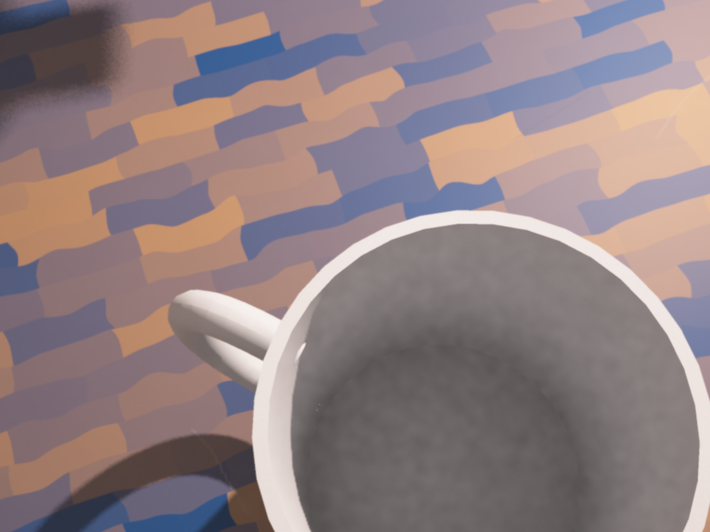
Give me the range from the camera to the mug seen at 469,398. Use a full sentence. The distance from the camera to the mug seen at 469,398 is 27cm.
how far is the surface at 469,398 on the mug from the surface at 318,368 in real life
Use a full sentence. Between the surface at 469,398 on the mug and the surface at 318,368, the distance is 6.9cm.
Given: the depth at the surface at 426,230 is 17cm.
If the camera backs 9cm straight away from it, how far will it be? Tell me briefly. That comes to 26cm.
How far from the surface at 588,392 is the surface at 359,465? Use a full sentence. The vector from the surface at 359,465 to the surface at 588,392 has a length of 7.1cm.
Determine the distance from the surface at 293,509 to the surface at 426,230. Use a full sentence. Between the surface at 293,509 and the surface at 426,230, the distance is 6.5cm.
